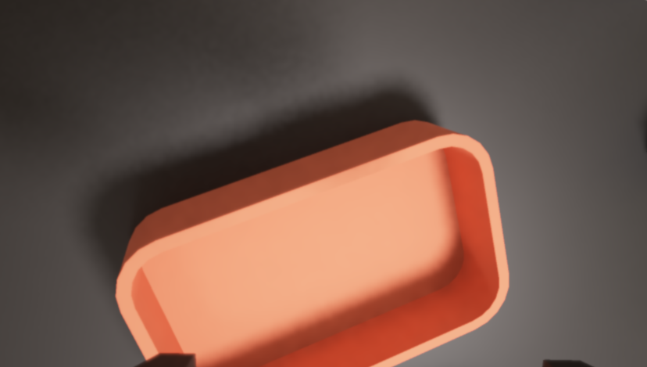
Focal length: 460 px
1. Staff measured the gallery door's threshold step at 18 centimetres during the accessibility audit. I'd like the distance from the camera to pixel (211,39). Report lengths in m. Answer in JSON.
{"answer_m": 0.133}
